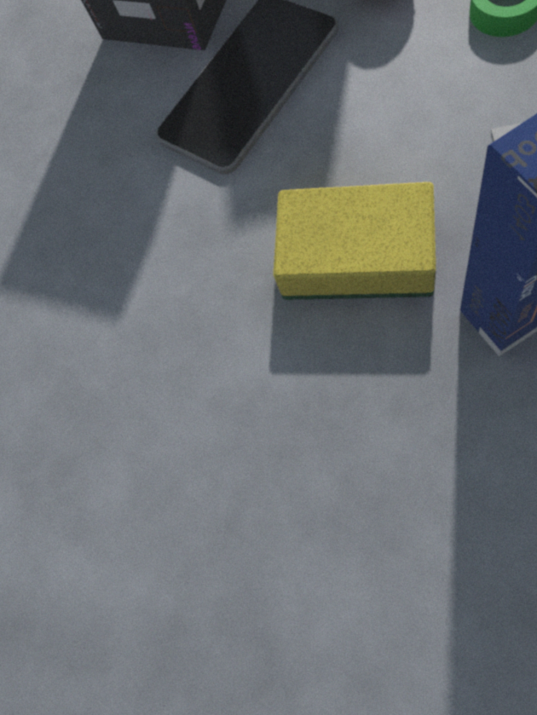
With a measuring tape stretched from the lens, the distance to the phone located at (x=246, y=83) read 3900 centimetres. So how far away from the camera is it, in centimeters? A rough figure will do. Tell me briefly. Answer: About 52 centimetres, going by the photo. Is 3900 centimetres a typo?
